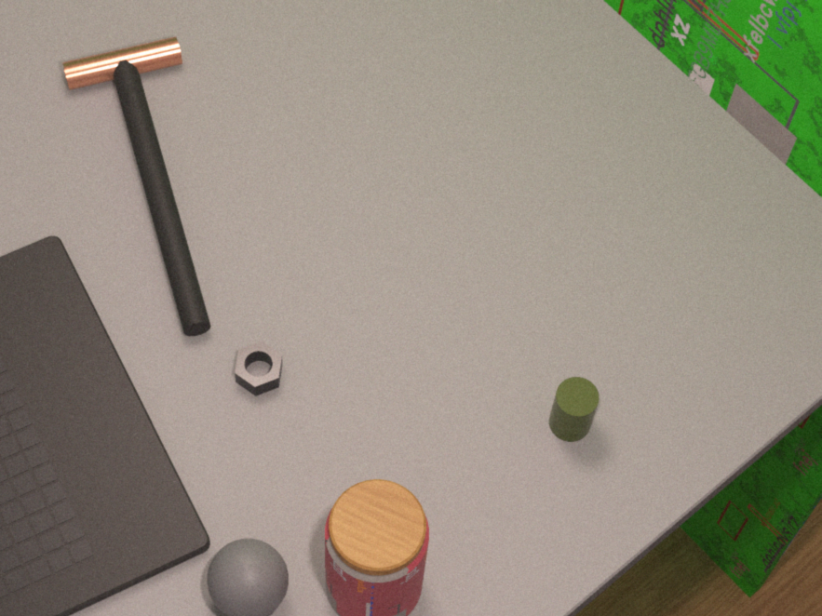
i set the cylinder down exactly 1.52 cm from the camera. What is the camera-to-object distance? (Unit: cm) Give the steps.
1.52 cm can't be right, so I'll go by the picture.
True size ~ 3.5 cm
Edge pixels: (553, 403), (593, 415)
Size in pixels = sqrt((593 - 553)**2 + (415 - 403)**2) = 42 px
Focal length ~ 1810 px
Distance from the camera = focal length * true size / size in pixels = 1810 * 3.5 / 42 = 150.8 cm
